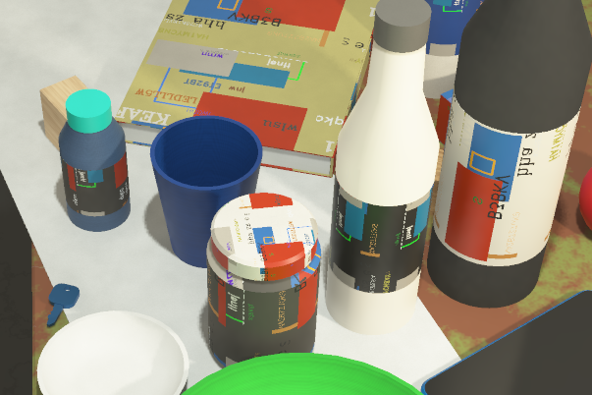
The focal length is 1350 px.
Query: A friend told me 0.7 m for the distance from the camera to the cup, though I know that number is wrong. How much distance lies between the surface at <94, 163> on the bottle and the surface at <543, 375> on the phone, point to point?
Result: 0.324 m
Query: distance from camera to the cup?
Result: 0.925 m
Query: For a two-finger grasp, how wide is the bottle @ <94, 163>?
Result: 0.044 m
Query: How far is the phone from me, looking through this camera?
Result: 0.849 m
